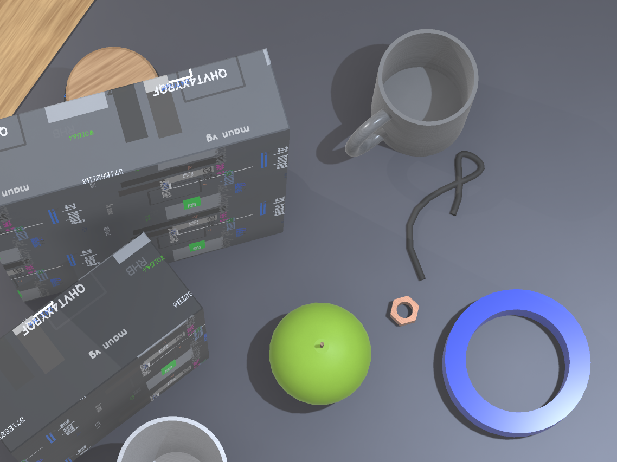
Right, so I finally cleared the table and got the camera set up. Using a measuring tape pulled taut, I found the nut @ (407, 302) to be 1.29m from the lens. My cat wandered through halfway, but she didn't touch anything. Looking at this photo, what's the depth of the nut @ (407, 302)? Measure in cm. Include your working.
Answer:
Depth ≈ 129.0 cm (your figure)
So the depth is 129.0 cm.
